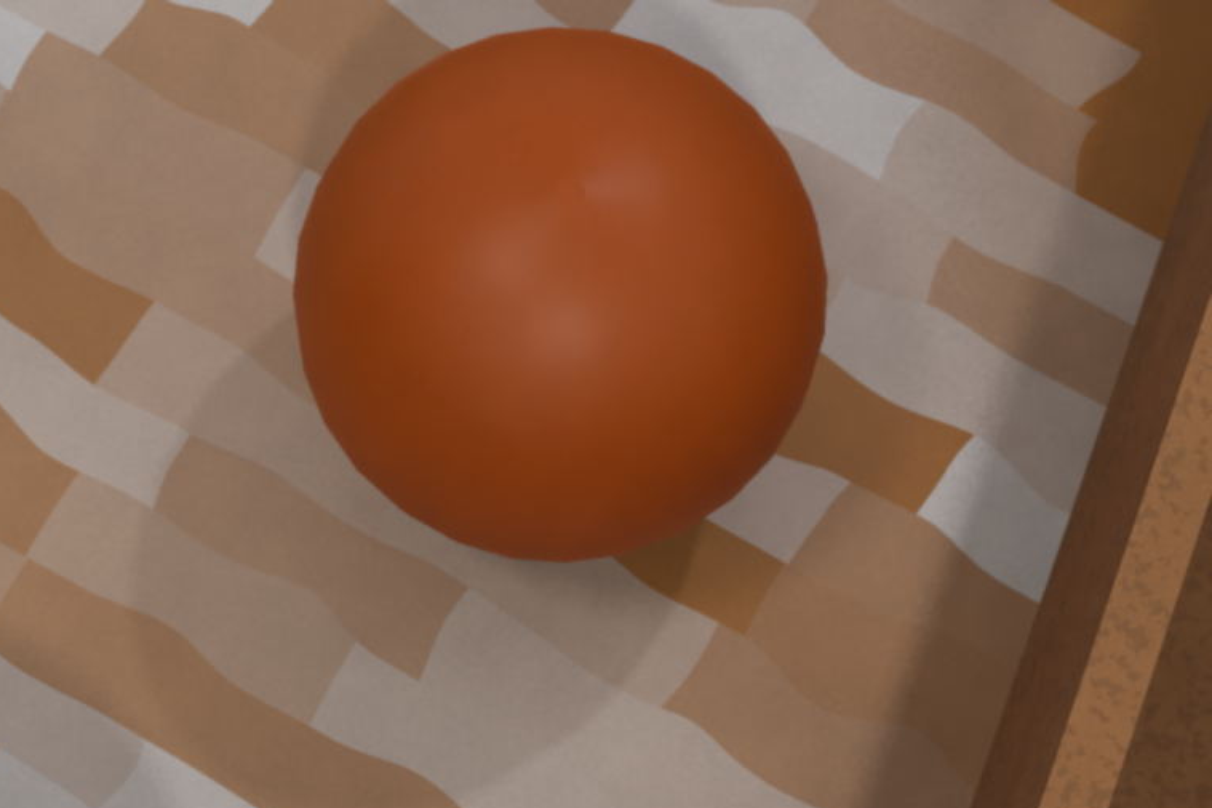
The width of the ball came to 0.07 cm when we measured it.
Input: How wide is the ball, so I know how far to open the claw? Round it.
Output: That 0.07 cm doesn't fit this picture. I'd estimate 0.07m.
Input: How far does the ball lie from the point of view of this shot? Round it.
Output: The depth is 0.37m.
